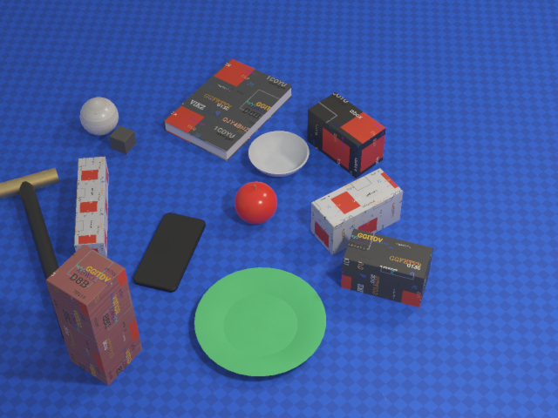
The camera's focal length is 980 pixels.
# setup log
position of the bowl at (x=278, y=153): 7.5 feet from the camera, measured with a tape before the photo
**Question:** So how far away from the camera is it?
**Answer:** The camera is 7.5 feet from the bowl at (x=278, y=153).

